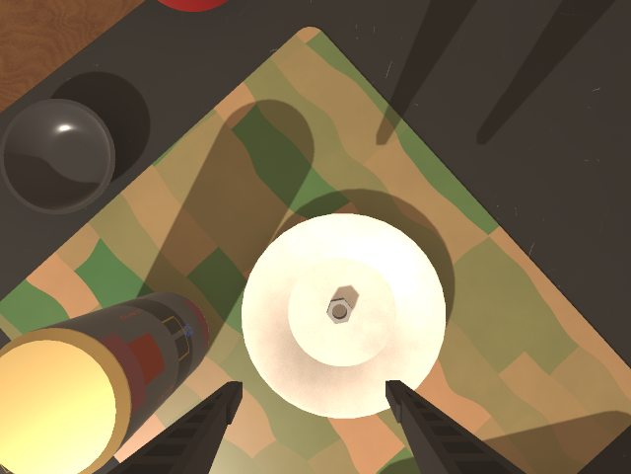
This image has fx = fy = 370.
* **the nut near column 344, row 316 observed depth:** 10 inches.
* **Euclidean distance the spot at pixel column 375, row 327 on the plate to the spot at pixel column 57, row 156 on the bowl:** 10 inches.
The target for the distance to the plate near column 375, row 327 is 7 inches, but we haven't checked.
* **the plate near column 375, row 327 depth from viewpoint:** 11 inches.
